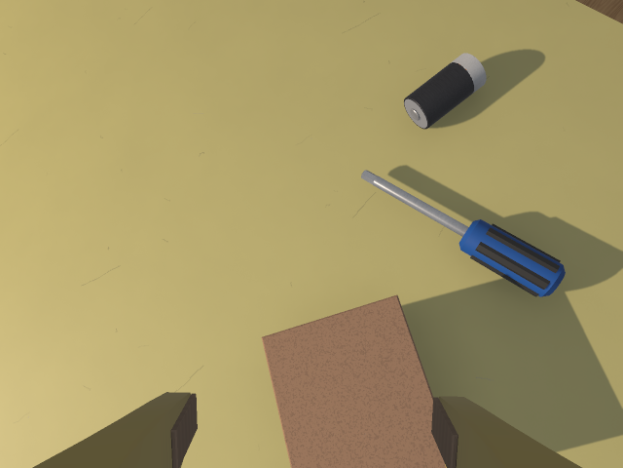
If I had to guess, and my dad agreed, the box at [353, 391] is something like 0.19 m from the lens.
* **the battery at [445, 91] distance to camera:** 0.27 m
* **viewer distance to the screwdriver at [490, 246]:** 0.24 m
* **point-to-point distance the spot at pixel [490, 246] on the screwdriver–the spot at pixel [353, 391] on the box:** 0.11 m
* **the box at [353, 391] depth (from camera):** 0.21 m
